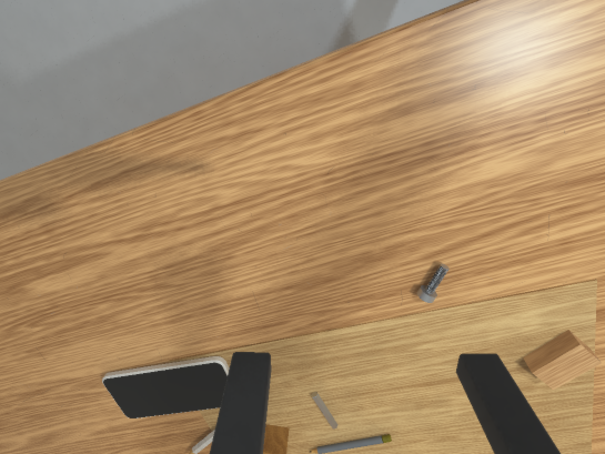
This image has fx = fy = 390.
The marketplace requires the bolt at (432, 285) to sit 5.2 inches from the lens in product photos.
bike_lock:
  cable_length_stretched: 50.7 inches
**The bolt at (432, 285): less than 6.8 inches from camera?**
No

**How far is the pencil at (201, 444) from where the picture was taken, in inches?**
17.4 inches from the camera.

